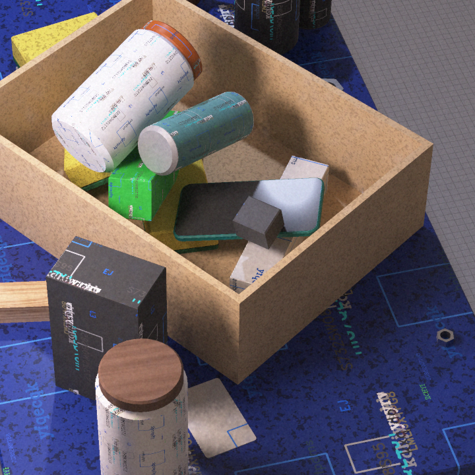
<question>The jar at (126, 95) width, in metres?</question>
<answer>Around 0.08 m across.</answer>
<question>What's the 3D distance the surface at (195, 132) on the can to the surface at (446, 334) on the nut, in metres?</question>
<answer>It's about 0.33 m.</answer>
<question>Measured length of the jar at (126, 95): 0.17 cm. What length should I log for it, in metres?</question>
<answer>That 0.17 cm doesn't fit this picture. I'd estimate 0.17 m.</answer>
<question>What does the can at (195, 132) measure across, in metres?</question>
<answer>I'd put it at 0.05 m.</answer>
